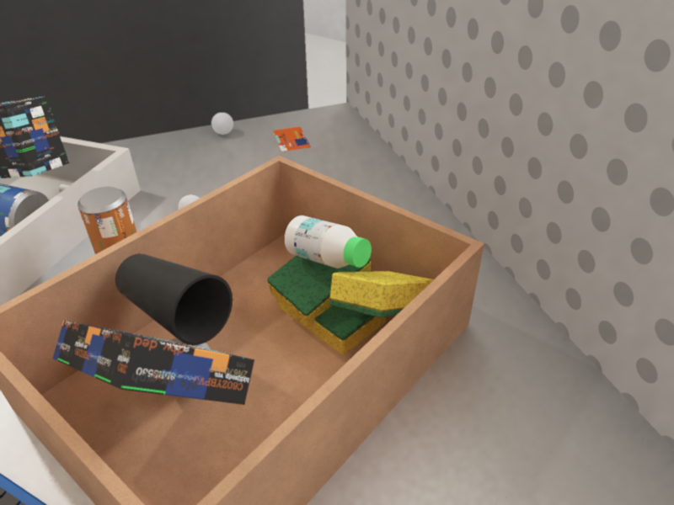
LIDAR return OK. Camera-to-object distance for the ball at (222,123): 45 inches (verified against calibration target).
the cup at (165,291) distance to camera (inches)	22
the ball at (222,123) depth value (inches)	45
